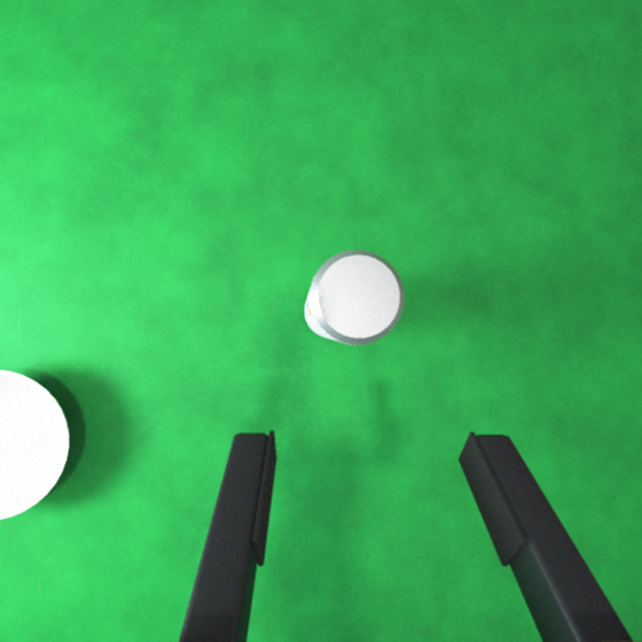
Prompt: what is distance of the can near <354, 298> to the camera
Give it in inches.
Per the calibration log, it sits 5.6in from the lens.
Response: 5.6

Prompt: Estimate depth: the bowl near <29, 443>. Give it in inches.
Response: 9.2

